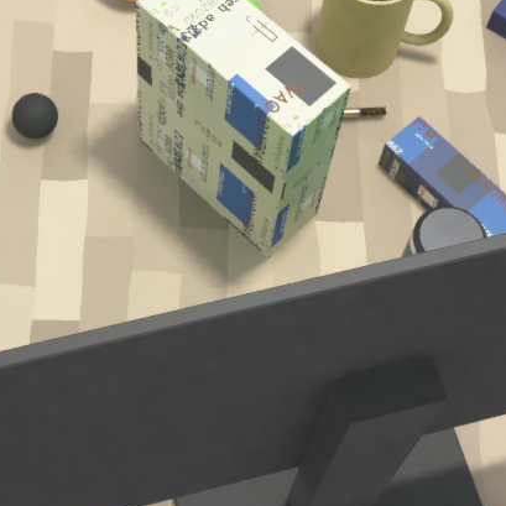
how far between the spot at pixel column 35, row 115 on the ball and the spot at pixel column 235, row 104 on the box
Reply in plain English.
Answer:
roughly 0.228 m
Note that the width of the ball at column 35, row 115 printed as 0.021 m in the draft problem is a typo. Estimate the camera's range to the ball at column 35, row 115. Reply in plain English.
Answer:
1.005 m.
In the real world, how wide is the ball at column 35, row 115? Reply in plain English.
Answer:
I'd estimate 0.037 m.
